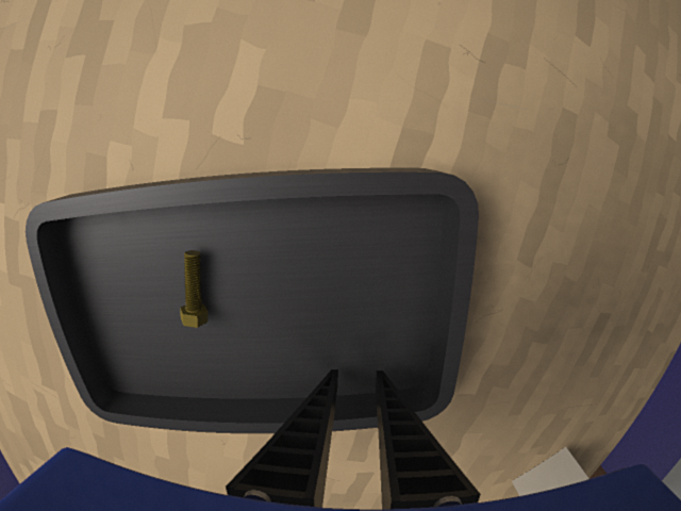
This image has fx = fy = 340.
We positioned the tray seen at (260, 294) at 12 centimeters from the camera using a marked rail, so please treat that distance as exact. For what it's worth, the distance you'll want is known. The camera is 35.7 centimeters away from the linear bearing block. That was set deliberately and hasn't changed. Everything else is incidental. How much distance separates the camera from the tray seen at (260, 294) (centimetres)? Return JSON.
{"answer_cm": 12}
